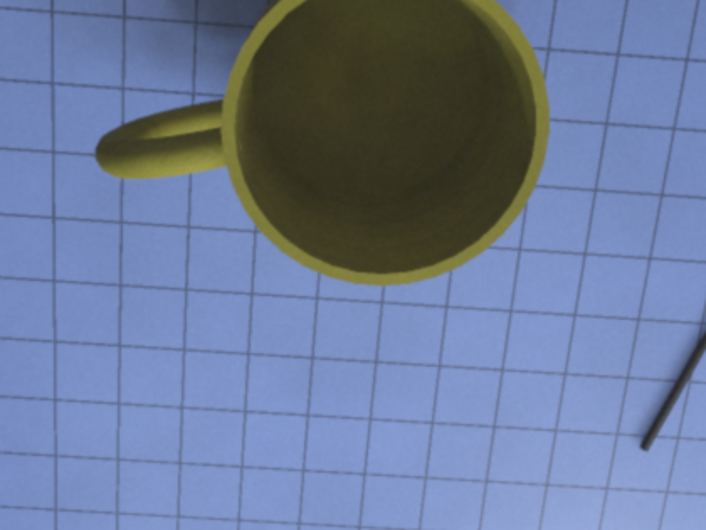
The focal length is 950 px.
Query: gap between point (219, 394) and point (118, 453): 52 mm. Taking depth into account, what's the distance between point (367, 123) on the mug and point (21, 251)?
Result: ~147 mm
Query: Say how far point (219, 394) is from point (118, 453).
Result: 52 mm
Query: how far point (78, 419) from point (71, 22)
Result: ~165 mm
